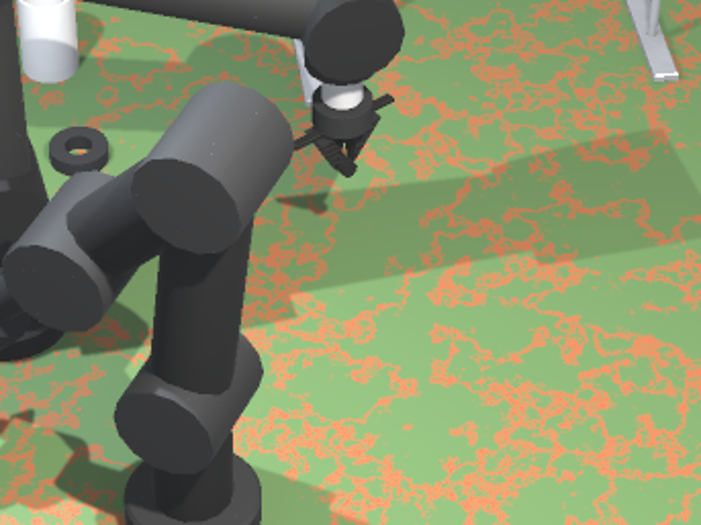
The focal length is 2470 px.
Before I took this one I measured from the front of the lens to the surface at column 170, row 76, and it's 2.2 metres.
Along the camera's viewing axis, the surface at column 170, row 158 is 1.53 metres out.
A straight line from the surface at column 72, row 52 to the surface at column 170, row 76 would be 0.09 metres long.
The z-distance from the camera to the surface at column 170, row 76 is 2.2 metres.
